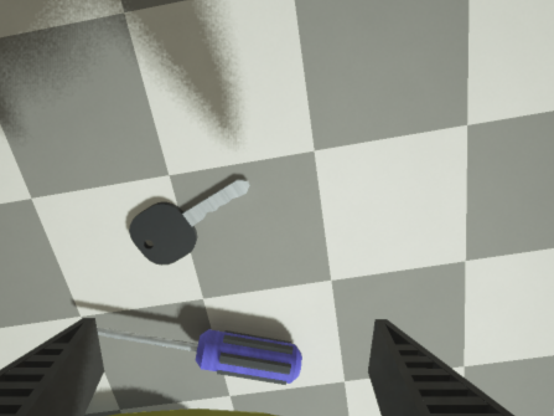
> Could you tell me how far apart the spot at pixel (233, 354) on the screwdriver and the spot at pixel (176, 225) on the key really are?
roughly 5.8 centimetres
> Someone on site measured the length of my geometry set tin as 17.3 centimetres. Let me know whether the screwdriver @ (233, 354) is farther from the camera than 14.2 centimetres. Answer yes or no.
yes
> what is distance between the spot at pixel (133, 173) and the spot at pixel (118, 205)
roughly 1.5 centimetres
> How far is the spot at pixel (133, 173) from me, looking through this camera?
roughly 15.8 centimetres
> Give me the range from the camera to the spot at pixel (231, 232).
roughly 16.7 centimetres
